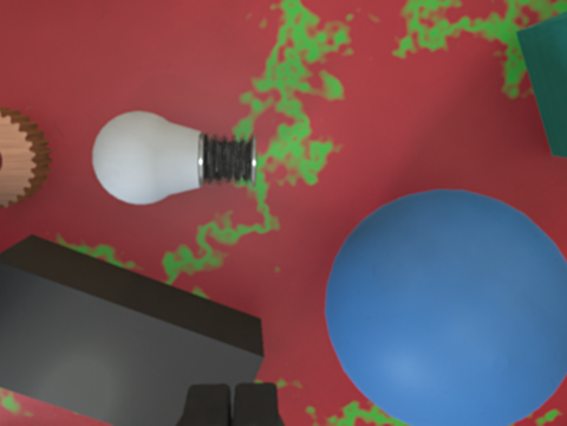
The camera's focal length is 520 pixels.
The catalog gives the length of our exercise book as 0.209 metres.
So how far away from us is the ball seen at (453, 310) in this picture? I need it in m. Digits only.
0.12
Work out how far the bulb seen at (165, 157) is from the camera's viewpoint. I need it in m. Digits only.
0.148
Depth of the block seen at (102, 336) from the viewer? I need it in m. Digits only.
0.151
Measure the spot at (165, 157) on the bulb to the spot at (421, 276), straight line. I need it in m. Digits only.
0.076
